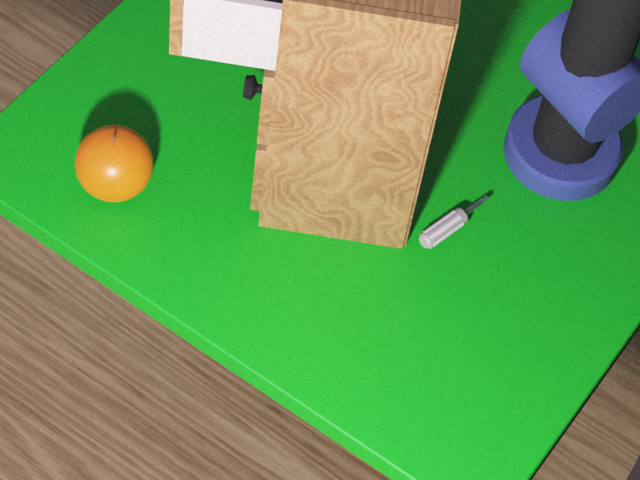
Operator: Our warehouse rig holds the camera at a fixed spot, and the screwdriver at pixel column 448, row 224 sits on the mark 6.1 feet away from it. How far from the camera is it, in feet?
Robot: 6.1 feet
